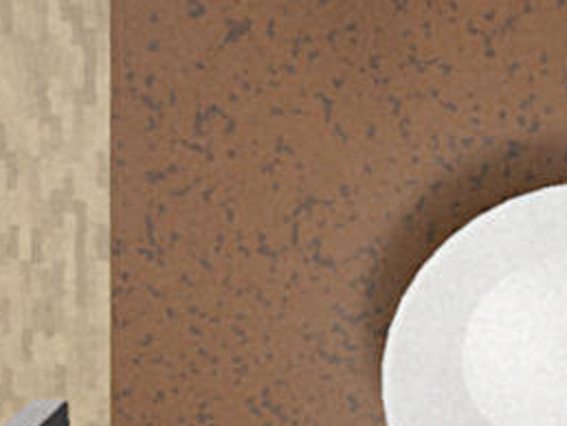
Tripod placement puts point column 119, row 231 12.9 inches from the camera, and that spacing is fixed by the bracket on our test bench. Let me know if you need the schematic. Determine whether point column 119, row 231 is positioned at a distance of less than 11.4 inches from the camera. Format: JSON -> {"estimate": false}
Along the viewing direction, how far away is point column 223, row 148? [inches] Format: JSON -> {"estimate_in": 12.1}
